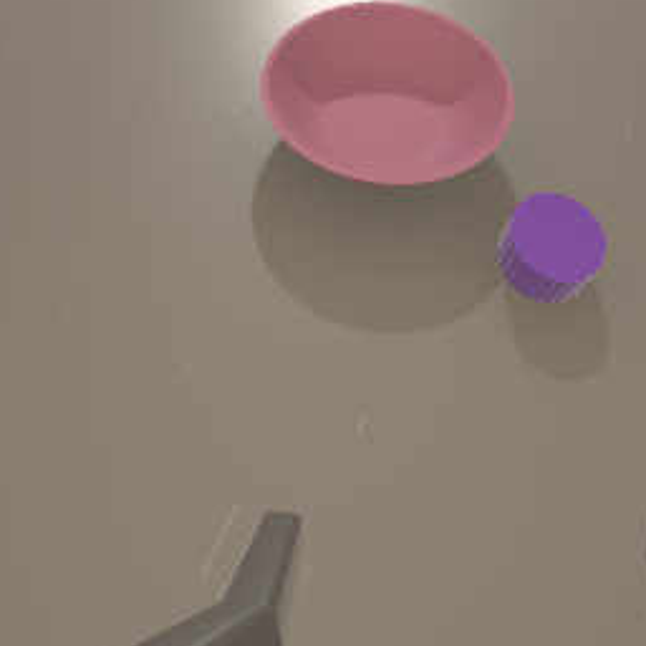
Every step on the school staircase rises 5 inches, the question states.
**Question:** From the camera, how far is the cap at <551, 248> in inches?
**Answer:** 8.3 inches

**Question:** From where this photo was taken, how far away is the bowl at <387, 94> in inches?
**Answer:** 10.1 inches

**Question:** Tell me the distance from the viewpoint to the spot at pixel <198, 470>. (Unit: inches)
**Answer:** 7.9 inches

